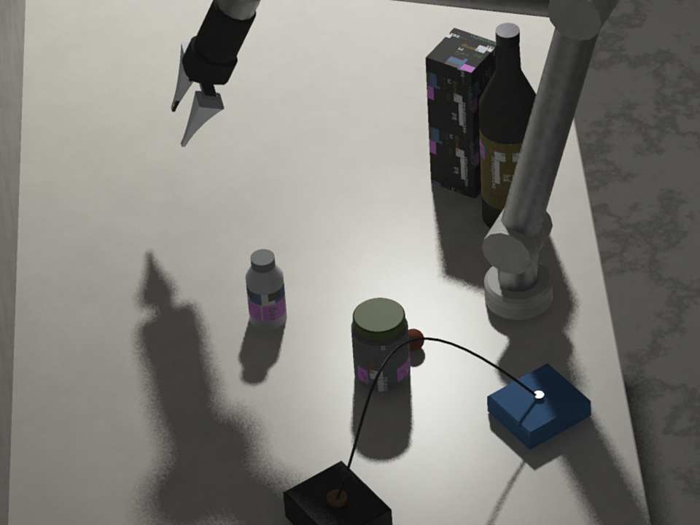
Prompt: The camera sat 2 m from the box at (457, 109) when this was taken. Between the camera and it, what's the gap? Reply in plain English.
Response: The distance from the camera to the box at (457, 109) is 2 m.

